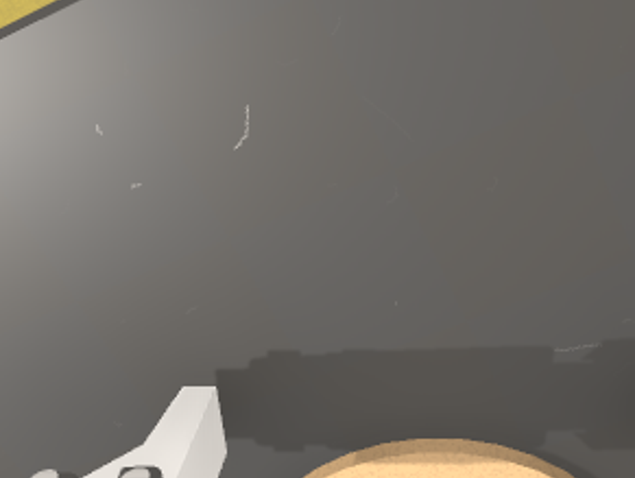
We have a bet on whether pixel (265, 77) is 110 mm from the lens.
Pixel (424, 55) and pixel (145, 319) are 78 mm apart.
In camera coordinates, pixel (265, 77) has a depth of 114 mm.
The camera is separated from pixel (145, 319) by 141 mm.
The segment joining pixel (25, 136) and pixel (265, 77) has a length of 47 mm.
